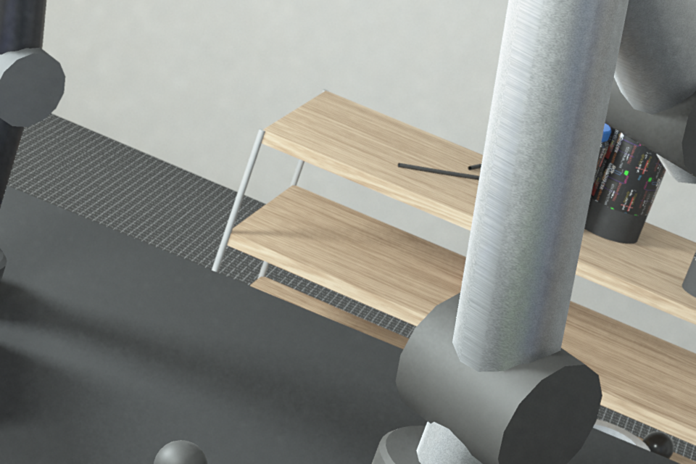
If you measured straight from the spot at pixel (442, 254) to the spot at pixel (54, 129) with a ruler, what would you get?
~1.95 meters.
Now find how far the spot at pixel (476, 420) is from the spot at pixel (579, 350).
~1.16 meters.
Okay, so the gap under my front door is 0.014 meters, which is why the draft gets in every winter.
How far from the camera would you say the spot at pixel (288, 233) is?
~2.84 meters.
